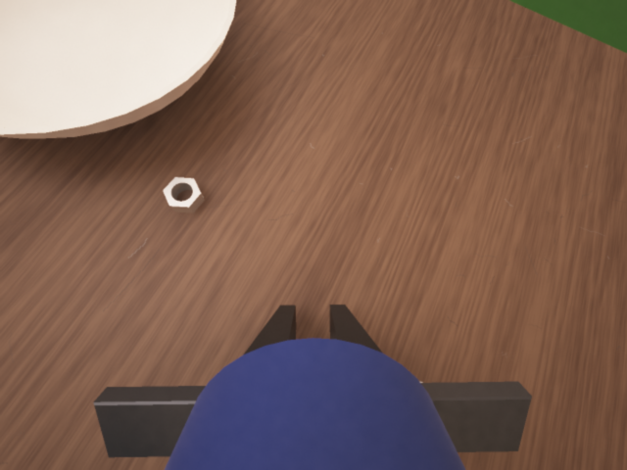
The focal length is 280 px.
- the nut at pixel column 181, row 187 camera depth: 151 mm
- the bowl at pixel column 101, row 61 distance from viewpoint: 170 mm
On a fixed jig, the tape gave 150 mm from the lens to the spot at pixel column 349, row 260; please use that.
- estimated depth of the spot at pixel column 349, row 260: 150 mm
